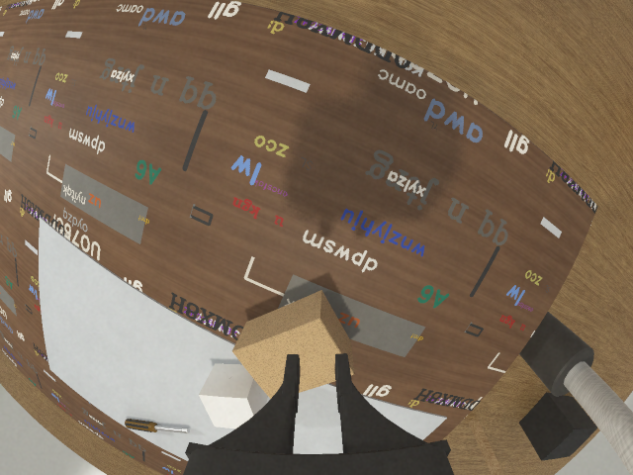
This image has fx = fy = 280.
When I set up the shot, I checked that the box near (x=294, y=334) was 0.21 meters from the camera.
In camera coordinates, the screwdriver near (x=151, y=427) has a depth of 0.32 meters.
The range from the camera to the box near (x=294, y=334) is 0.21 meters.
